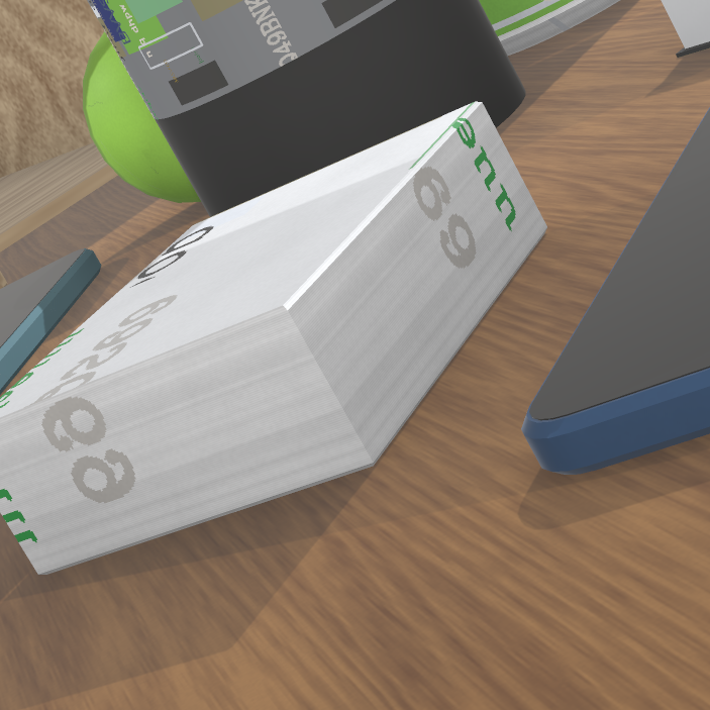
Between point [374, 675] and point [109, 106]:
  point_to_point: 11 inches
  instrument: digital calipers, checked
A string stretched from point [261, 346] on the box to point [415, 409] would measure 0.9 inches.
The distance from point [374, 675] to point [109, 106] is 11 inches.
